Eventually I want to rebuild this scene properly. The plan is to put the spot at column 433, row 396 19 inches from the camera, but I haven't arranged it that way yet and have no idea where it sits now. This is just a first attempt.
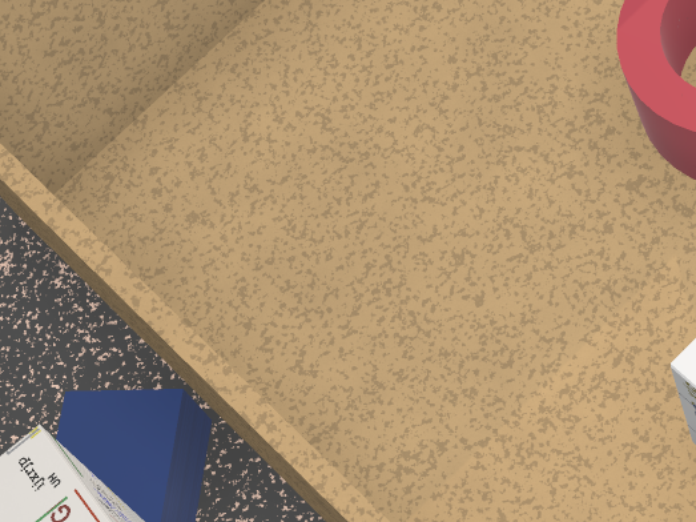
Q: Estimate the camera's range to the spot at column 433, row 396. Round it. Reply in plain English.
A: Maybe 38 inches.
